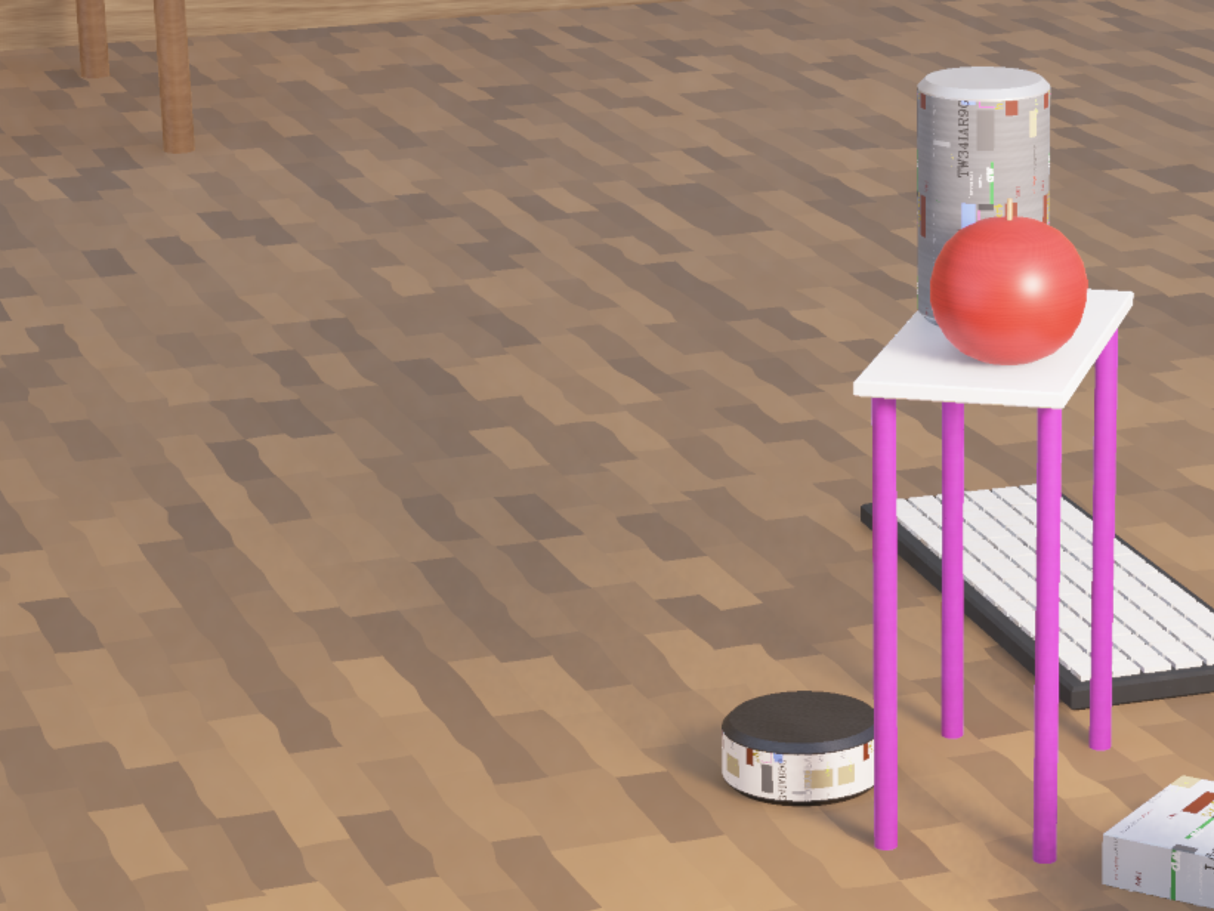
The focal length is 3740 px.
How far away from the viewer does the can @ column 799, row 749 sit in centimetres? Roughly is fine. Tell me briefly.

Roughly 192cm from the viewpoint.

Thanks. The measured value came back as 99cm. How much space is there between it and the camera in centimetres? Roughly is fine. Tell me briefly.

Based on your figure, 99cm.

